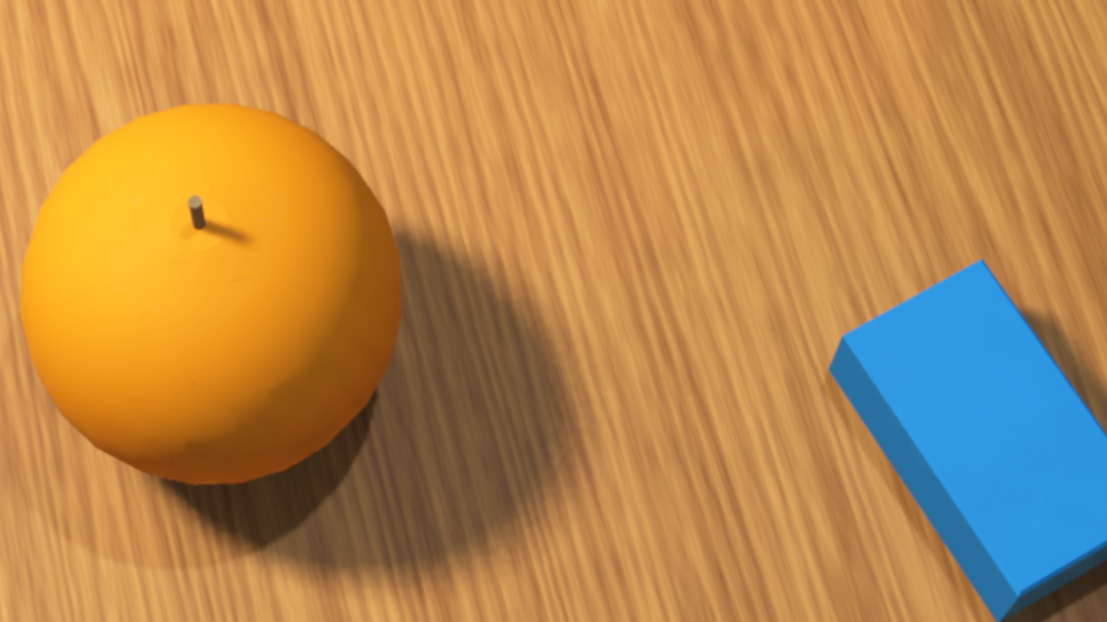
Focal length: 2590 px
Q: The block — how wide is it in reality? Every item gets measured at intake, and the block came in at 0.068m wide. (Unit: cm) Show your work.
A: Physical size ≈ 6.8 cm (from the question)
No estimate is needed, so the answer is 6.8 cm.
